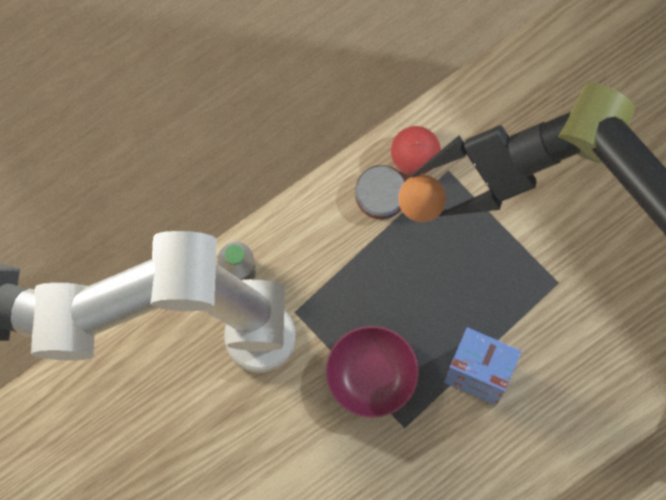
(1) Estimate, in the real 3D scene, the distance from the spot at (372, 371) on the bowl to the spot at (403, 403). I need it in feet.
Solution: 0.3
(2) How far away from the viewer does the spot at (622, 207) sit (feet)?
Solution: 10.6
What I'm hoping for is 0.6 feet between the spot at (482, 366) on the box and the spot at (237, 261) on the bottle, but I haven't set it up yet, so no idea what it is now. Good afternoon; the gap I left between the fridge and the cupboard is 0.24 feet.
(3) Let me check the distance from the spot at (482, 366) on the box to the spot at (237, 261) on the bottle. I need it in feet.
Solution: 1.3
